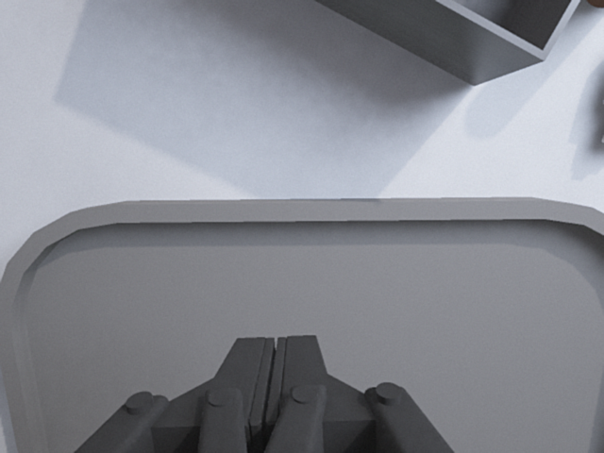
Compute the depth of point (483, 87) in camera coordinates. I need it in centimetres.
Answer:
Point (483, 87) sits about 15.4 centimetres away.
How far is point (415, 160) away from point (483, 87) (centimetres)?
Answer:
Around 4 centimetres, point to point.
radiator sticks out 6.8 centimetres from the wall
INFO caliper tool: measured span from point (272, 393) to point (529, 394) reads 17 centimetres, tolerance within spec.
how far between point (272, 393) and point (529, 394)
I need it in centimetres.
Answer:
It comes to 17 centimetres.
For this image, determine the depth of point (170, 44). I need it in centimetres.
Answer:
Depth: 15.3 centimetres.
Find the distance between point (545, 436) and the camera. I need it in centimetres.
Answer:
The camera is 18.8 centimetres from point (545, 436).
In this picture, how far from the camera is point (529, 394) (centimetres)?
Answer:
The camera is 18.3 centimetres from point (529, 394).
